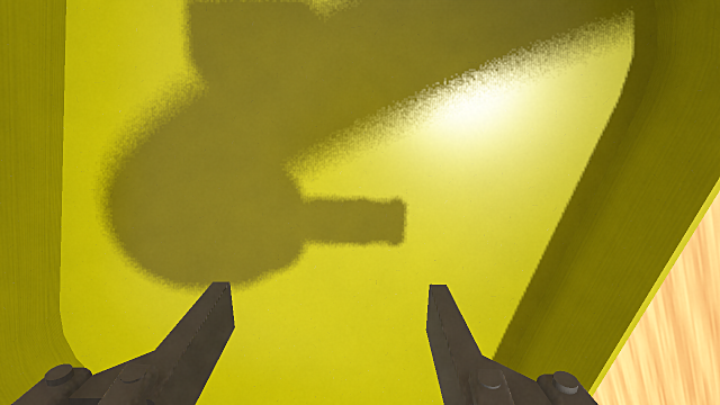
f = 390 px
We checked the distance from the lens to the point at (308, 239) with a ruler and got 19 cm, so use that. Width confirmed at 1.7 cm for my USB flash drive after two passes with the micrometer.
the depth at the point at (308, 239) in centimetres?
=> 19
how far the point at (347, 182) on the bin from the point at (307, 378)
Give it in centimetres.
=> 11.7
